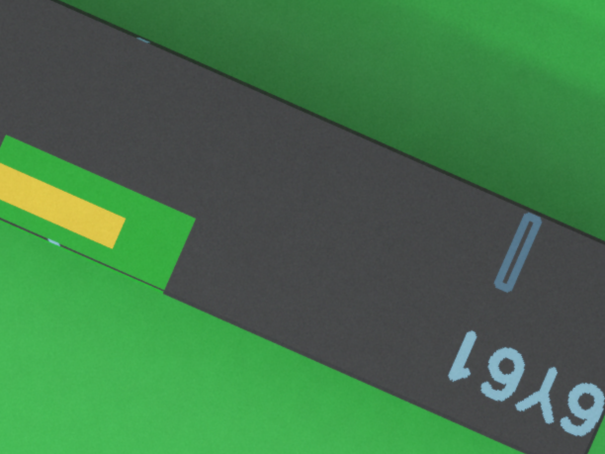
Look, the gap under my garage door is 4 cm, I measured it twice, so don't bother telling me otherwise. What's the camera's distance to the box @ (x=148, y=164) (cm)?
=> About 40.9 cm.
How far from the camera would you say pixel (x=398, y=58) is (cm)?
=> The depth is 45.4 cm.
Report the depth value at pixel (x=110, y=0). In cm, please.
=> Its depth is about 45.1 cm.
